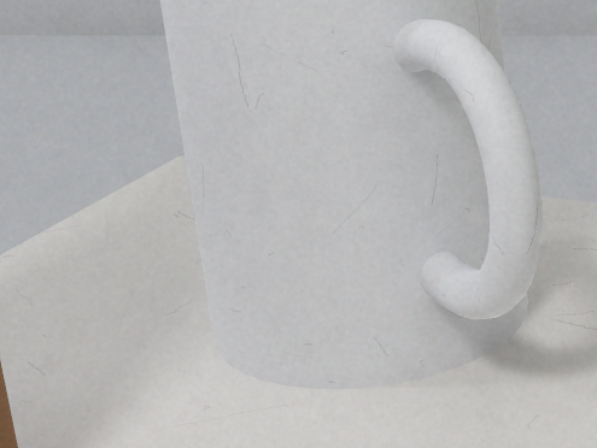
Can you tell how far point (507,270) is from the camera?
36.6 centimeters

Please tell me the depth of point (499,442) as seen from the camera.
37.4 centimeters

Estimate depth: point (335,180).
38.7 centimeters

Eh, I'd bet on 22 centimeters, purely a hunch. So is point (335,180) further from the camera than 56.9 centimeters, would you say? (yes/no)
no

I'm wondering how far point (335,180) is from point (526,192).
4.6 centimeters

